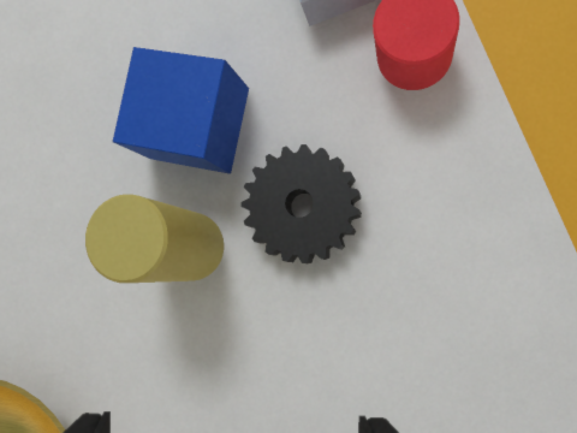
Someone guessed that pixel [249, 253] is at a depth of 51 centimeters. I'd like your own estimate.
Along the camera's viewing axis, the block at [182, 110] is 29 centimeters out.
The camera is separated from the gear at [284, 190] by 31 centimeters.
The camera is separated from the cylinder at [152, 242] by 25 centimeters.
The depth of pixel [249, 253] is 33 centimeters.
